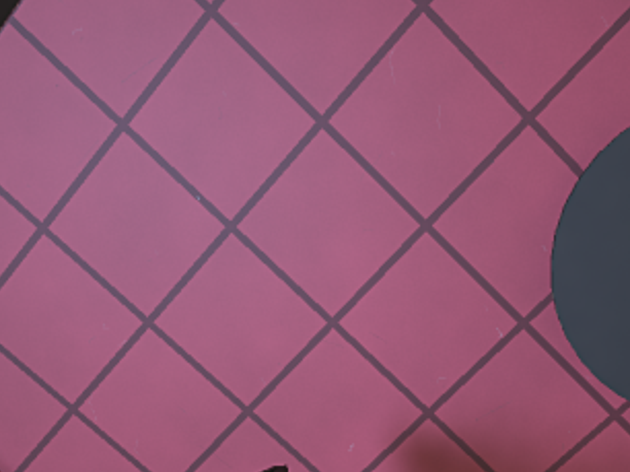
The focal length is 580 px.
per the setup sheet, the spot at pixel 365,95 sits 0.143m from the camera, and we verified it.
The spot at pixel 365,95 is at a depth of 0.143m.
